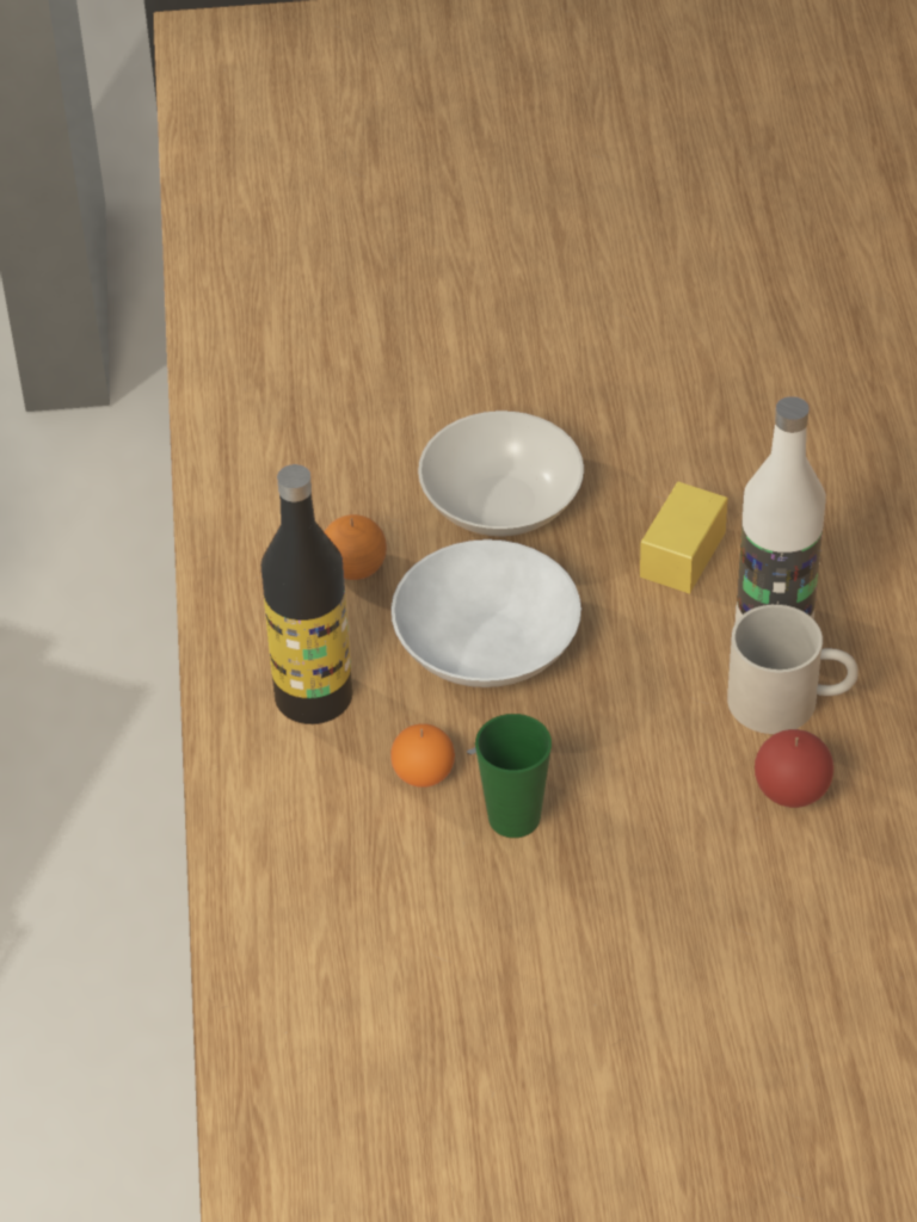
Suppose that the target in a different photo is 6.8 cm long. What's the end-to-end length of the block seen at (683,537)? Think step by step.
Distance from the camera ≈ 297.8 cm
Edge pixels: (657, 581), (709, 492)
Size in pixels = √((709 − 657)² + (581 − 492)²) = 103 px
Focal length ≈ 2990 px
Real size = distance from the camera × size in pixels ÷ focal length = 297.8 × 103 ÷ 2990 = 10.3 cm
